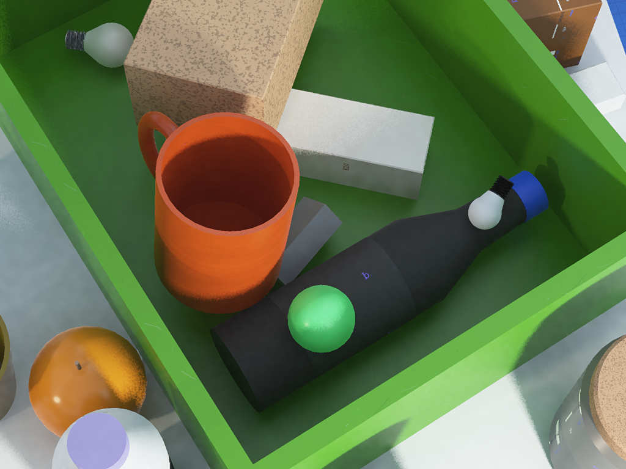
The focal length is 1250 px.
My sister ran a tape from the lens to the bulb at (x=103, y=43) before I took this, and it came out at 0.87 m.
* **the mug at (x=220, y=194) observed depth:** 0.796 m
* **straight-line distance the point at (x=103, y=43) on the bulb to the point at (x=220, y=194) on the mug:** 0.157 m
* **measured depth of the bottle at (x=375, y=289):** 0.767 m
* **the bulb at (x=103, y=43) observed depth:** 0.87 m
